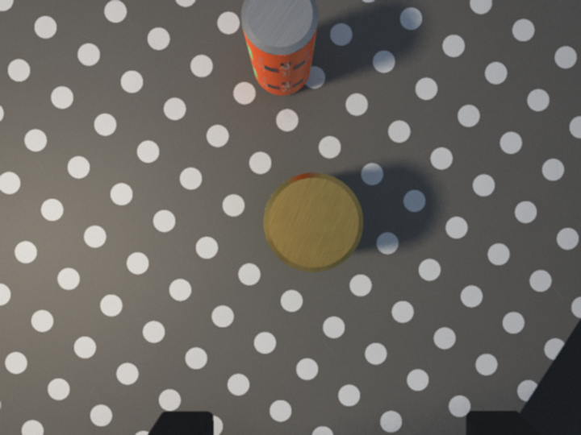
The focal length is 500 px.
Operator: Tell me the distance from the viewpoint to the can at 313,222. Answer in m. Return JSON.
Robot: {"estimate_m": 0.364}
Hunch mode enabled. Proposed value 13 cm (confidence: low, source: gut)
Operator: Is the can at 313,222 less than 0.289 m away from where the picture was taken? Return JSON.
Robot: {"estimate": false}
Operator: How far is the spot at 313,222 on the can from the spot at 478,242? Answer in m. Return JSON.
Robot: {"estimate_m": 0.198}
